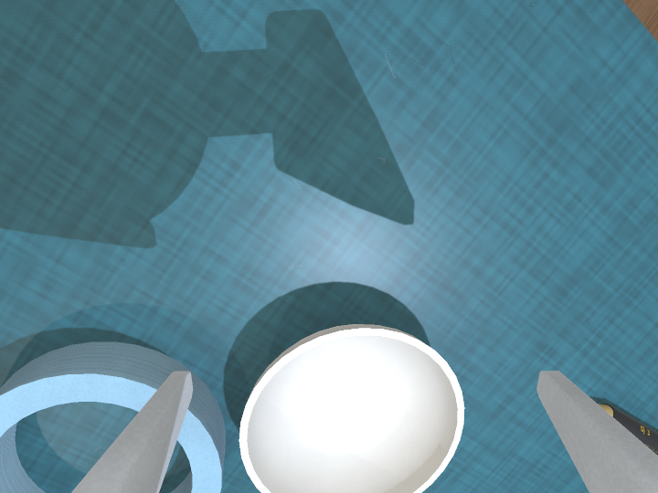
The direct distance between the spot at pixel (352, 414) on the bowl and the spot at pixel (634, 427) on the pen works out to 146 millimeters.
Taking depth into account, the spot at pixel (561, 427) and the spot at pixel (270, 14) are 156 millimeters apart.
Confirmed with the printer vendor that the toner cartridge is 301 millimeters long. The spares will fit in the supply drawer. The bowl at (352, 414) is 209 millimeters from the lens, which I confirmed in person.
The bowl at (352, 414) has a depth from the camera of 209 millimeters.
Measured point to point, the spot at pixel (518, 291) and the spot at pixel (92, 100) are 191 millimeters apart.
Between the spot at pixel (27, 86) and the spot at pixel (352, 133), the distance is 115 millimeters.
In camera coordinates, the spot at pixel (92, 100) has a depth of 160 millimeters.
